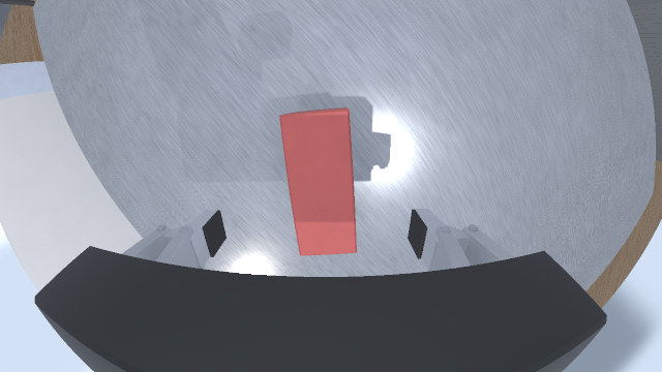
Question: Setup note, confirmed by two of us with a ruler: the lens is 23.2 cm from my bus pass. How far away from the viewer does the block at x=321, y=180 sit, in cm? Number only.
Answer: 14.8

